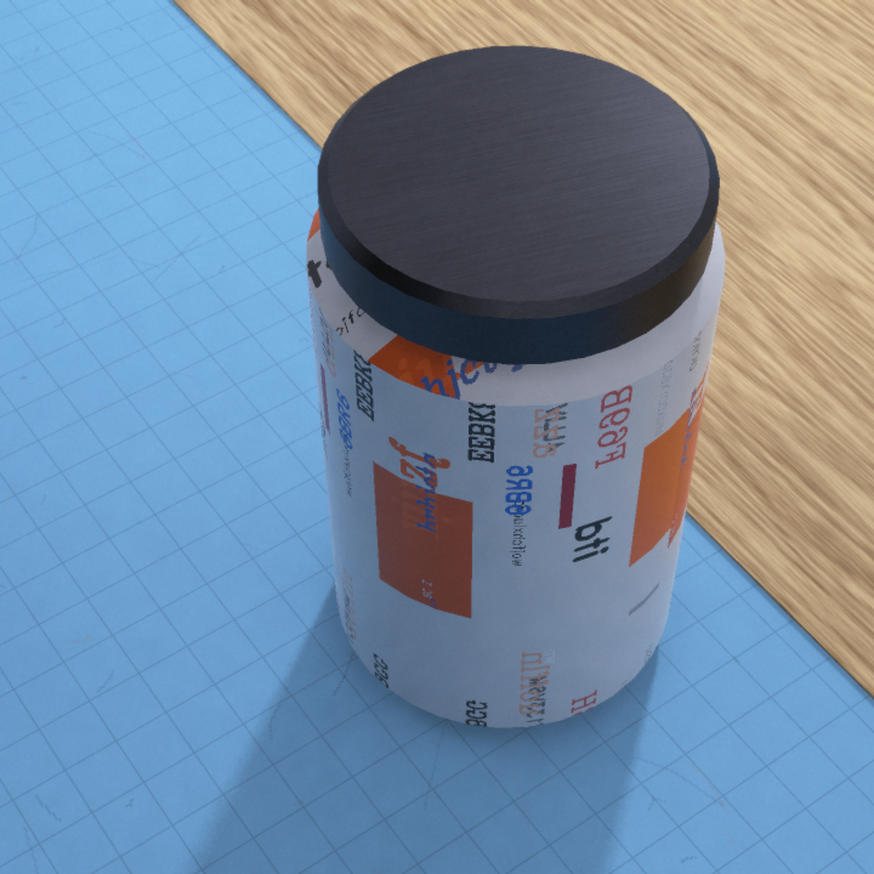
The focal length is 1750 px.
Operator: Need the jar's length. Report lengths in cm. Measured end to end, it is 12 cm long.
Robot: 12 cm
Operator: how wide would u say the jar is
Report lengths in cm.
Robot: approx. 6 cm
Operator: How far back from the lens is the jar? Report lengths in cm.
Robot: approx. 24.8 cm
